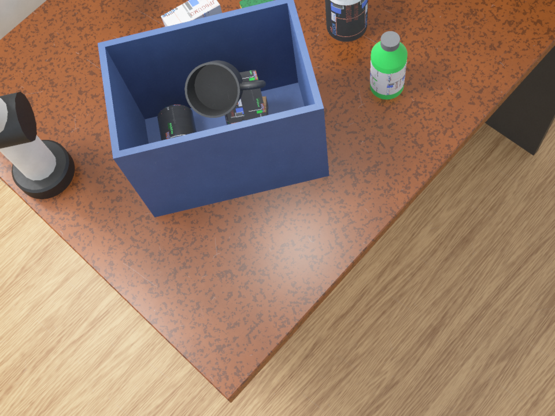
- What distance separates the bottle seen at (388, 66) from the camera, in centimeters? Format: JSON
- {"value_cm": 113.1}
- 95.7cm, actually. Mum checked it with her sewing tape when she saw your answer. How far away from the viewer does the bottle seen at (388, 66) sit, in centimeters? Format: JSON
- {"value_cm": 95.7}
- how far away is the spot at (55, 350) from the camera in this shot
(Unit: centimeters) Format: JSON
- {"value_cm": 162.4}
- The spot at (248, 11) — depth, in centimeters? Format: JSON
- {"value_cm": 88.7}
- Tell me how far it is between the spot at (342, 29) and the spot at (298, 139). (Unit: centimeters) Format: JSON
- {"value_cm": 25.6}
